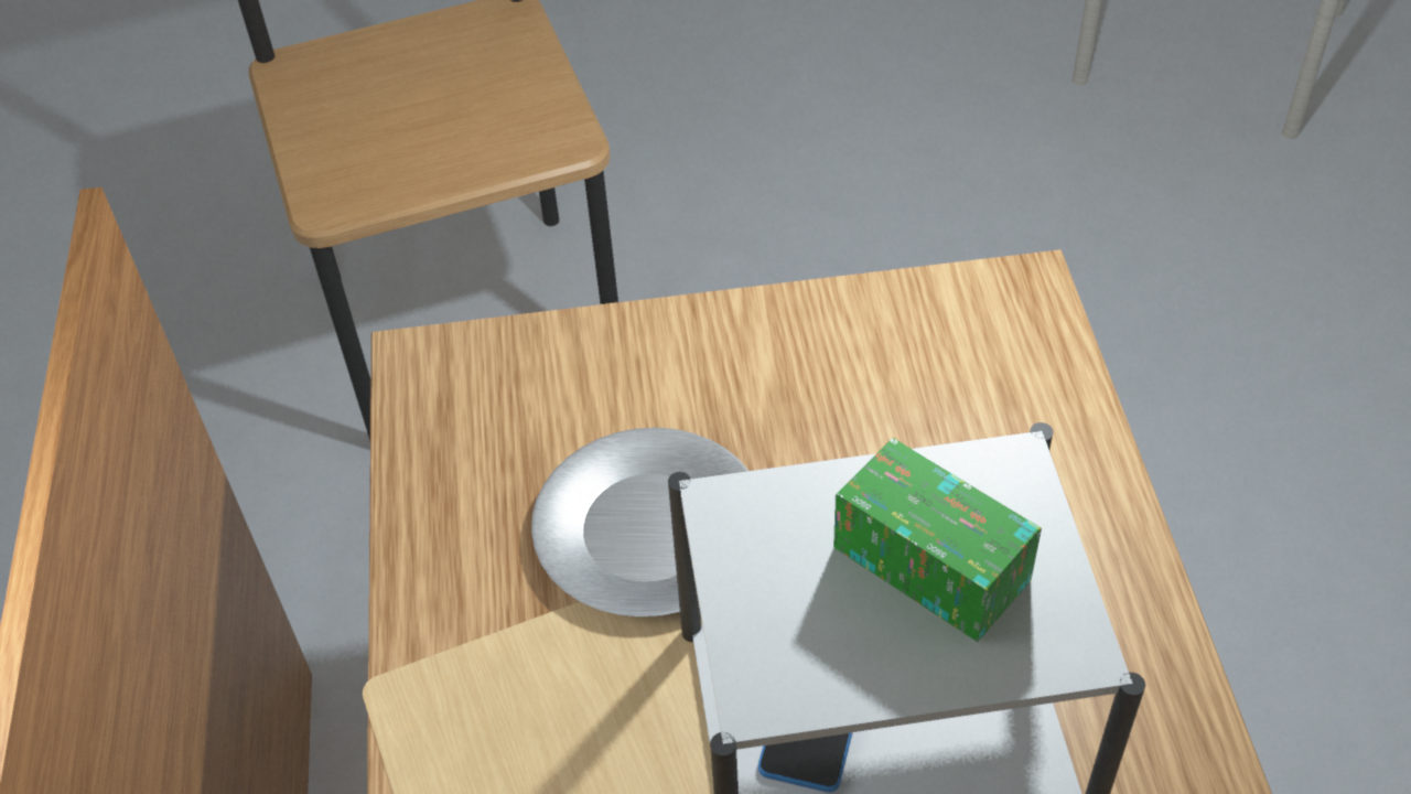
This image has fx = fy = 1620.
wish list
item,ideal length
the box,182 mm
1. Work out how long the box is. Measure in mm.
Roughly 146 mm at its longest.
